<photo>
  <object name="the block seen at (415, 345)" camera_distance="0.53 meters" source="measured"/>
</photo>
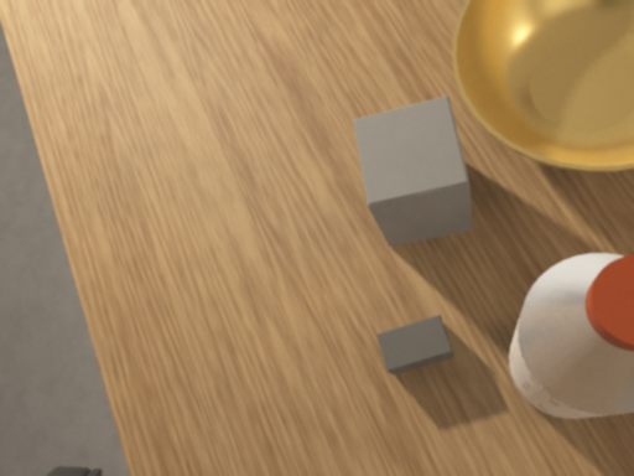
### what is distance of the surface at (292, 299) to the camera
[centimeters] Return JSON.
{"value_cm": 61.9}

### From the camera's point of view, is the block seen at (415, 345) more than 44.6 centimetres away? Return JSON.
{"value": true}

